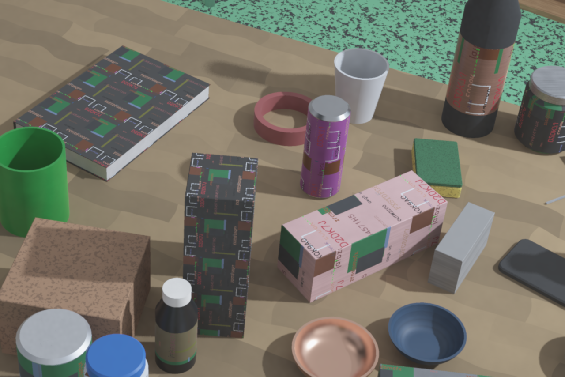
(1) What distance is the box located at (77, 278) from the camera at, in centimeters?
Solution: 120.5
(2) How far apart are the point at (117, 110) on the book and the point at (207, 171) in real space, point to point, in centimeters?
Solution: 40.6
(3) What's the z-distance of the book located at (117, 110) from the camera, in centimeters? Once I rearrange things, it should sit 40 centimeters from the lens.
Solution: 153.3
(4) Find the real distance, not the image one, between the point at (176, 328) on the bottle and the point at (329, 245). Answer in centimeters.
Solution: 21.9
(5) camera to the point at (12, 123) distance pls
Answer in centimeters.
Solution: 153.4
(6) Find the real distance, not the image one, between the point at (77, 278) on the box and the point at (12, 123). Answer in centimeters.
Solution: 40.5
